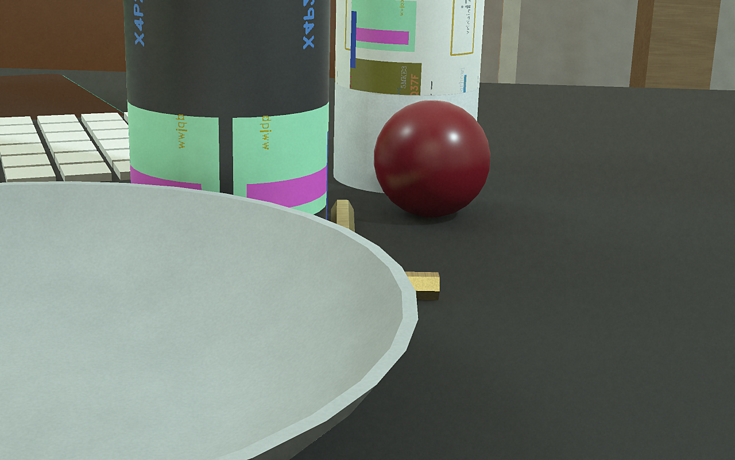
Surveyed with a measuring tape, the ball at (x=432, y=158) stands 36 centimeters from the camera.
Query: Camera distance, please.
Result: 36 centimeters
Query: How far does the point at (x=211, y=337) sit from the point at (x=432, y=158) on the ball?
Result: Approximately 13.3 centimeters
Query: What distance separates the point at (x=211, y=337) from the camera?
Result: Approximately 25.5 centimeters
